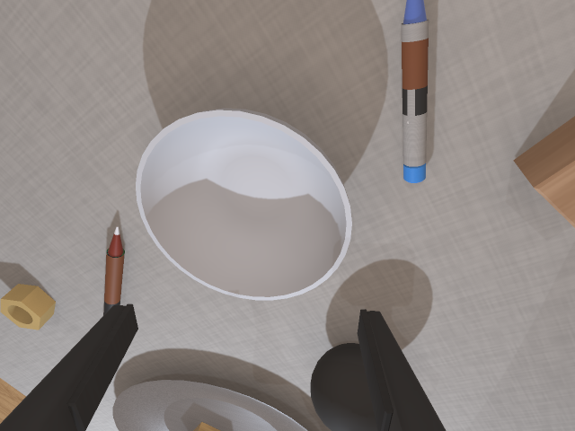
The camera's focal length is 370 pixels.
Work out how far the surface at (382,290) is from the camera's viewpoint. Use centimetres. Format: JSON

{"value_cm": 26.6}

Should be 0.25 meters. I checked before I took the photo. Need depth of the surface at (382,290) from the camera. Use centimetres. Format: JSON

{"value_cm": 25}

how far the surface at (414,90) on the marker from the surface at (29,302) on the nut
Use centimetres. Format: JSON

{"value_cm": 34.3}

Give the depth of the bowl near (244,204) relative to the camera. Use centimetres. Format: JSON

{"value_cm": 22.9}

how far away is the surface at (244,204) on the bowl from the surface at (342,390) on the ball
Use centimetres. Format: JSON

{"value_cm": 13.6}

